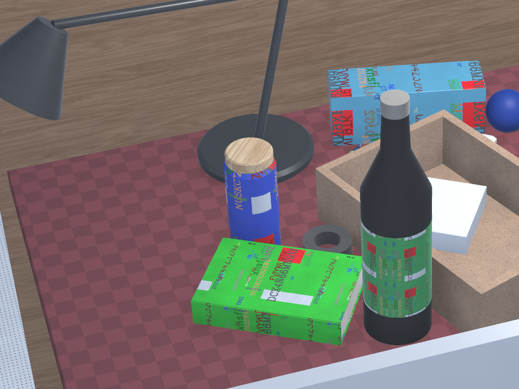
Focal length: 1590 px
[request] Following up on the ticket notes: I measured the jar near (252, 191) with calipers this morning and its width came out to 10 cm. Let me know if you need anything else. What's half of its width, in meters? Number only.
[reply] 0.05
